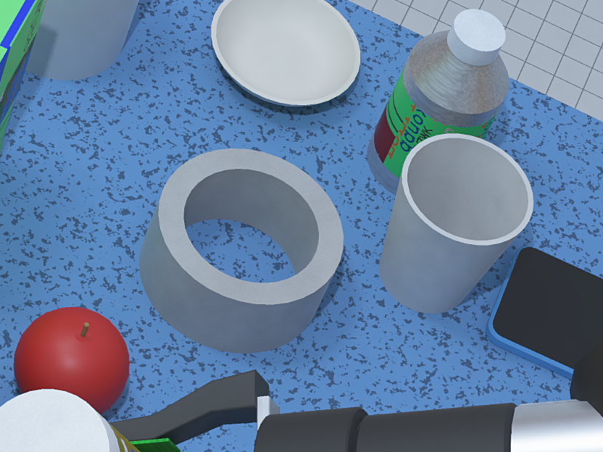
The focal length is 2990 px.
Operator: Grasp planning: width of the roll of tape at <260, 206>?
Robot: ~0.1m
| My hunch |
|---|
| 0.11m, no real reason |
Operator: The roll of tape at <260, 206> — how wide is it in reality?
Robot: ~0.1m
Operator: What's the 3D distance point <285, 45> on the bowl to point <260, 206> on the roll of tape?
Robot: ~0.14m
